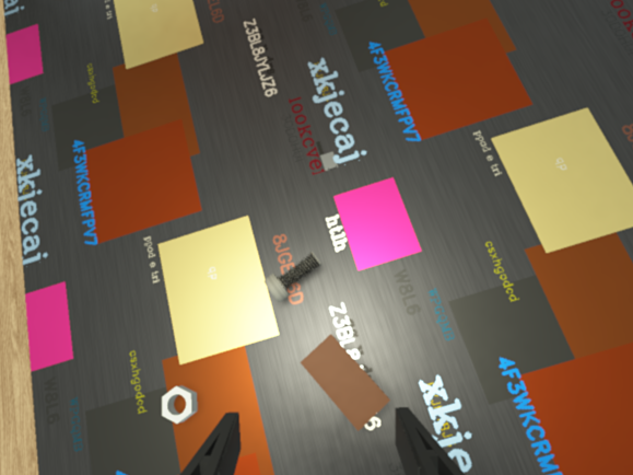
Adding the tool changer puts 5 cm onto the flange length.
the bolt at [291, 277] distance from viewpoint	27 cm
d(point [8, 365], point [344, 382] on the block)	145 cm
